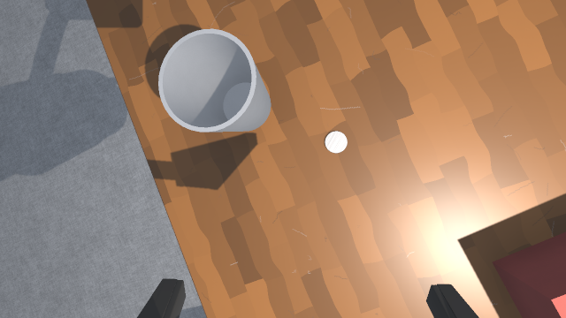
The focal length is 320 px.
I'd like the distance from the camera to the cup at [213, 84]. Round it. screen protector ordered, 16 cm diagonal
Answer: The cup at [213, 84] is at a depth of 27 cm.
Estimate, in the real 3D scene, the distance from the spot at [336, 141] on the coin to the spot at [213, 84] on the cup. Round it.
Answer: The Euclidean distance from the spot at [336, 141] on the coin to the spot at [213, 84] on the cup measures 12 cm.
